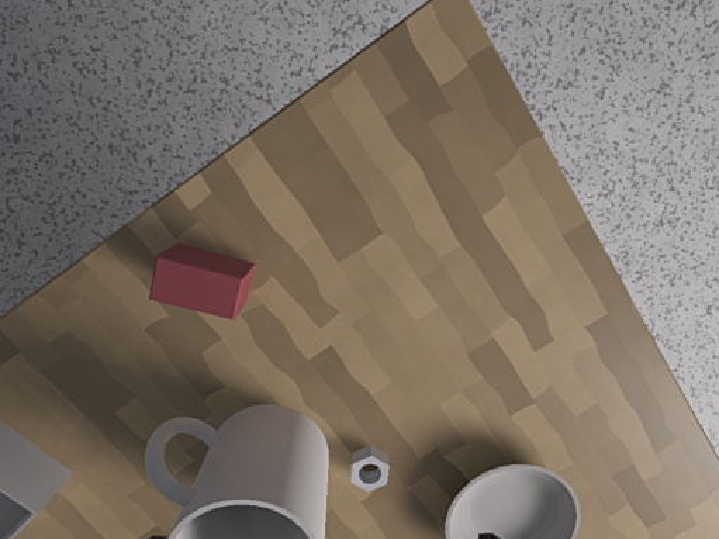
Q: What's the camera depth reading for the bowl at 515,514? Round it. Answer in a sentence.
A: The depth of the bowl at 515,514 is 0.37 m.
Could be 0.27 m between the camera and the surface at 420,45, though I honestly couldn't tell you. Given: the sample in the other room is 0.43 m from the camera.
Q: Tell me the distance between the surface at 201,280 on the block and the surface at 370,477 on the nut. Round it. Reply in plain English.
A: Straight-line distance, the surface at 201,280 on the block to the surface at 370,477 on the nut: 0.19 m.
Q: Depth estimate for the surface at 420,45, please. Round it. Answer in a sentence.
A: The camera sees the surface at 420,45 at a depth of 0.3 m.
